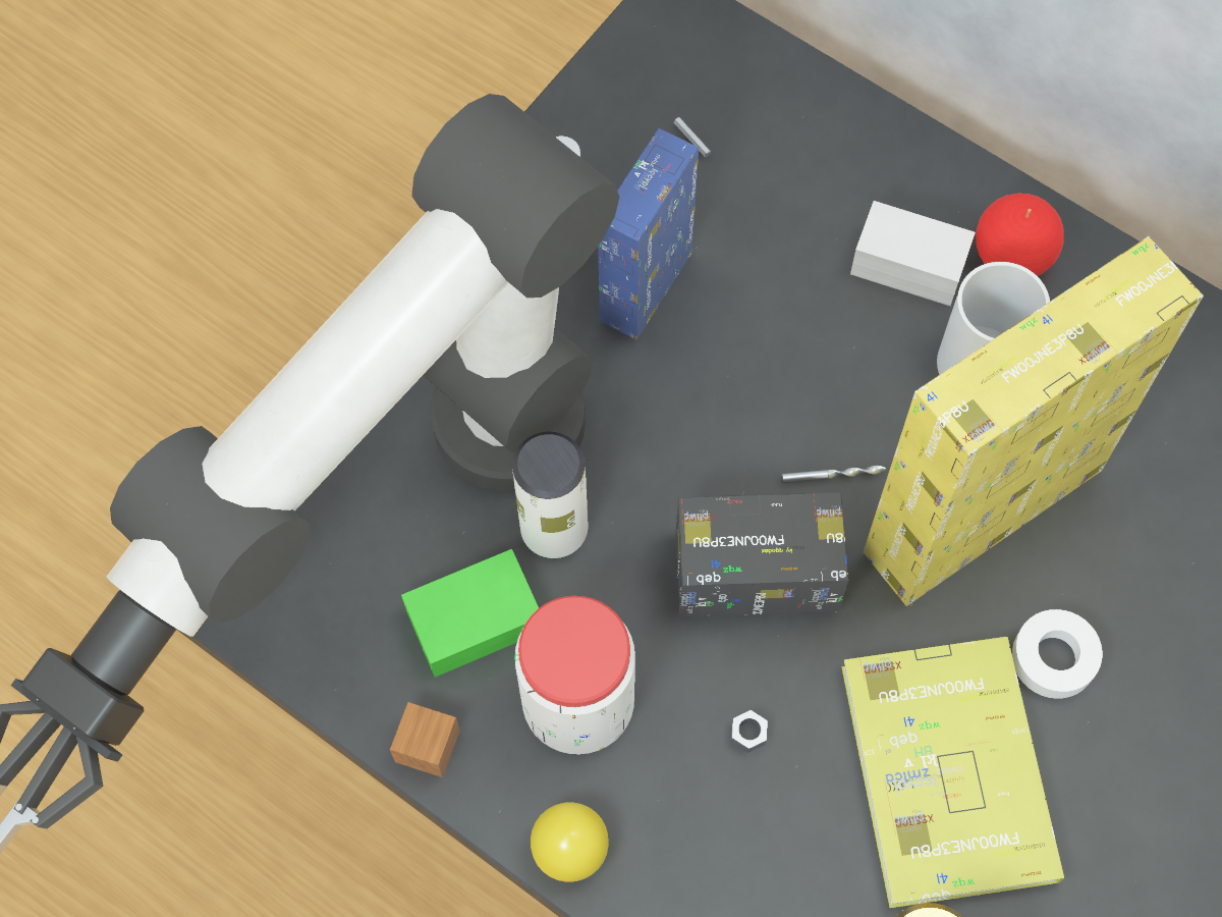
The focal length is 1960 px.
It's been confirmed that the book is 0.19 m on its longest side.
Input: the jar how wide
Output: ~0.08 m
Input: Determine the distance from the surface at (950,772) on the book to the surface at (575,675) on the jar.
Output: ~0.31 m
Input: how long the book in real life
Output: 0.19 m
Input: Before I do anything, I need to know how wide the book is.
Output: ~0.13 m
